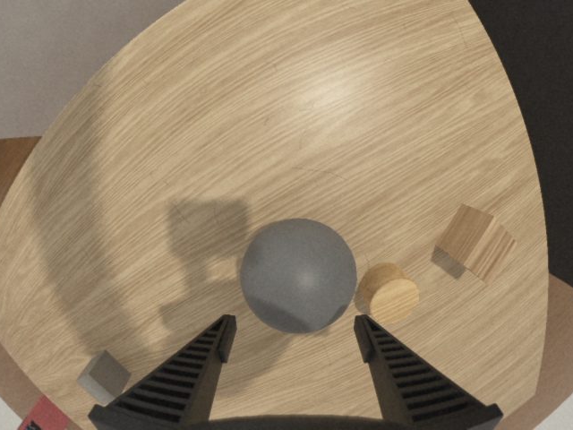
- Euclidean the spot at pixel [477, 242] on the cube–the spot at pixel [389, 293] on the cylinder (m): 0.069
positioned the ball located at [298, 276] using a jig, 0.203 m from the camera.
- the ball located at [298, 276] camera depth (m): 0.203
